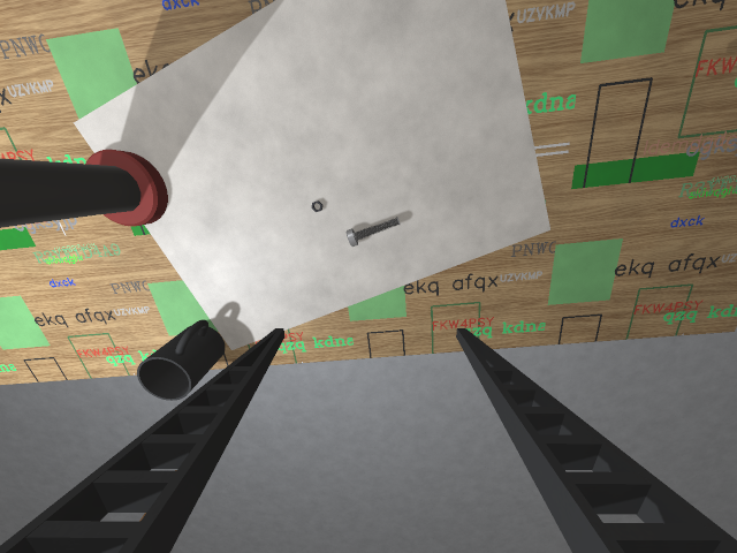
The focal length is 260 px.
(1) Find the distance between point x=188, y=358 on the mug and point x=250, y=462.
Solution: 144.7 cm
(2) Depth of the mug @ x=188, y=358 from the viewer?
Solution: 34 cm
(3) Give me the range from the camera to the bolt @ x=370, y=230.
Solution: 32.9 cm
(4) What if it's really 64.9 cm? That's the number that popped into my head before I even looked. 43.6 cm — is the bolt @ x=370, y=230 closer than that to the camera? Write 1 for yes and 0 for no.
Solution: 1
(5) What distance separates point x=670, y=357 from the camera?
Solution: 111.4 cm
